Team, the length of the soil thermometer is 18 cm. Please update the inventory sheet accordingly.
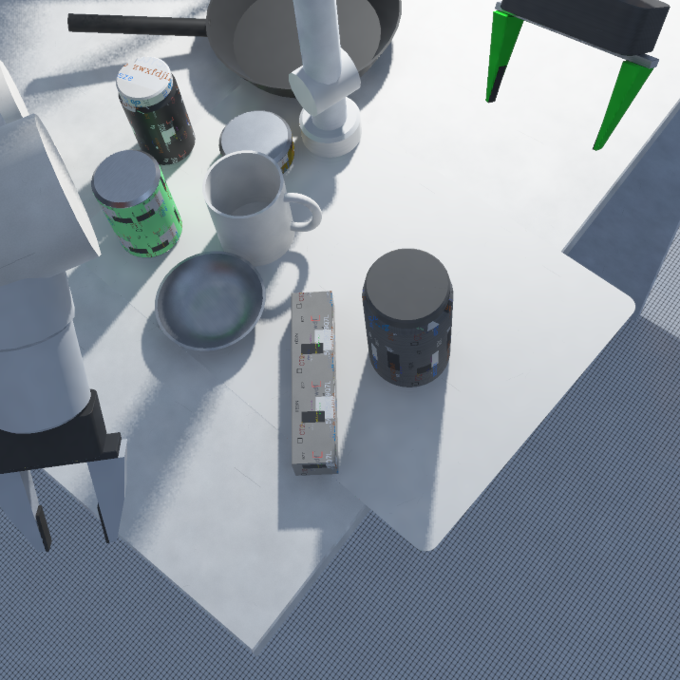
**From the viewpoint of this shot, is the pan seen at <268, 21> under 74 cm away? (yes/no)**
No.

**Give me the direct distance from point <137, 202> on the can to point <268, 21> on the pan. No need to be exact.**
37 cm.

